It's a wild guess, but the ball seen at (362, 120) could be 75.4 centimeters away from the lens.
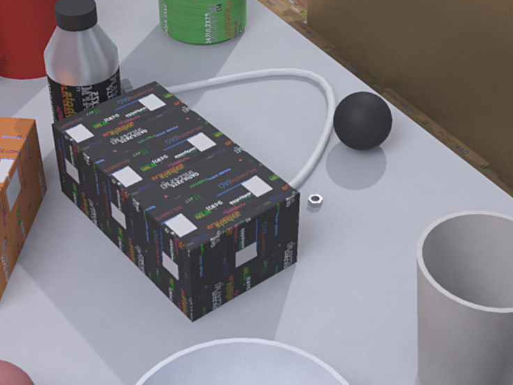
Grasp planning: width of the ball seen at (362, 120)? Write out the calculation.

Distance ≈ 75.0 cm
Edge pixels: (333, 121), (392, 121)
Apparent span = 392 - 333 = 59 px
Focal length ≈ 960 px
Real span = distance · apparent span / focal length = 75.0 · 59 / 960 = 4.6 cm
